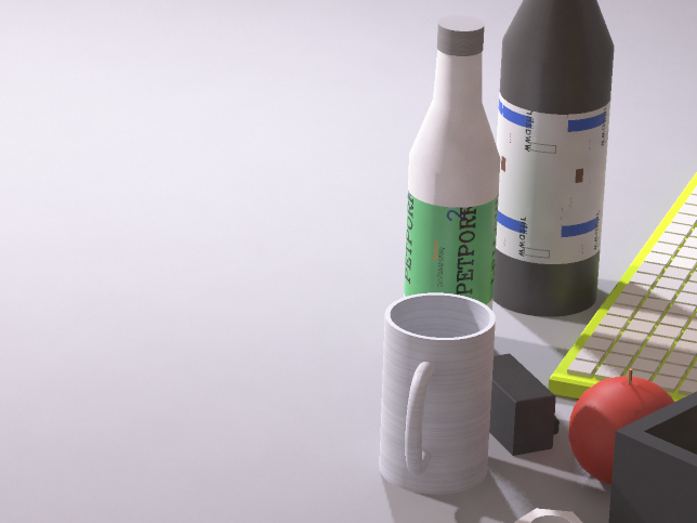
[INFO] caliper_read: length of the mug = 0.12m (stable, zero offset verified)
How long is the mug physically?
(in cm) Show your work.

True span = 12.0 cm, as given
No estimate is needed, so the answer is 12.0 cm.
